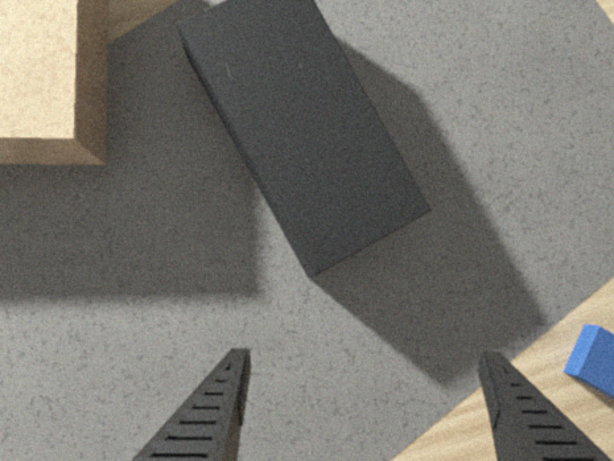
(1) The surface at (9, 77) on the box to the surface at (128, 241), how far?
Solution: 0.081 m
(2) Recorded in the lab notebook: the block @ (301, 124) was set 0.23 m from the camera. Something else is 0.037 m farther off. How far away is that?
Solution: 0.267 m
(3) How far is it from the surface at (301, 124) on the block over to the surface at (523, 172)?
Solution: 0.108 m
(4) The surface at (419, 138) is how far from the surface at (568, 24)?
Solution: 0.092 m
